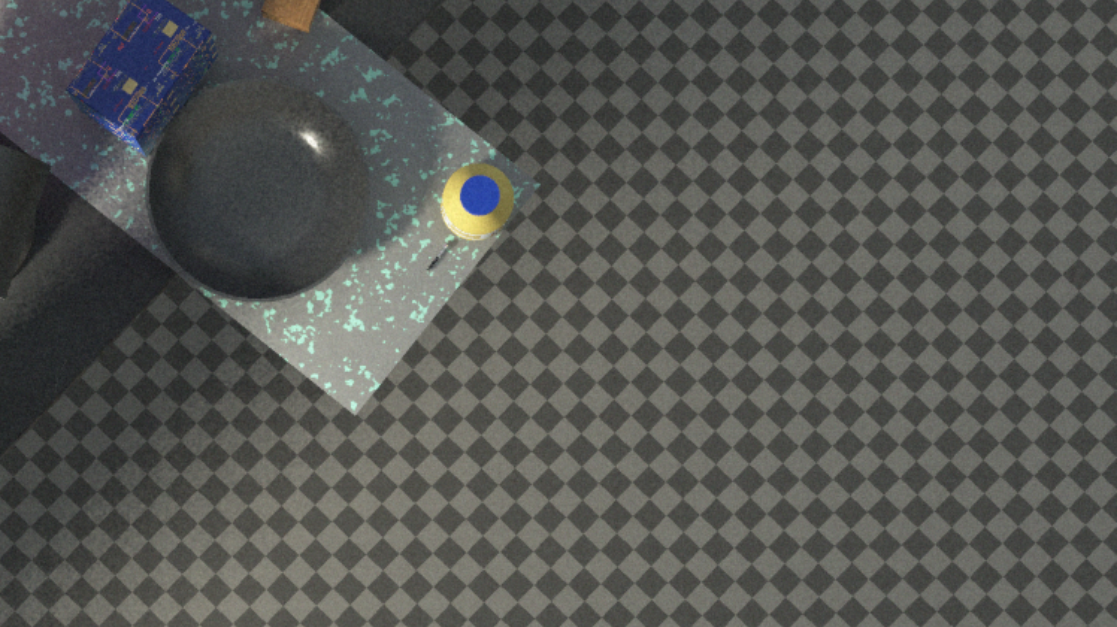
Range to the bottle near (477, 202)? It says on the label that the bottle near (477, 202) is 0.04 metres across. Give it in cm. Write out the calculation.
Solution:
True size ≈ 4.0 cm (given)
Opposite edges: (445, 186), (508, 217)
Apparent size = √((508 - 445)² + (217 - 186)²) = 70 px
Focal length ≈ 3990 px
Depth = focal length × true size / apparent size = 3990 × 4.0 / 70 = 228.0 cm
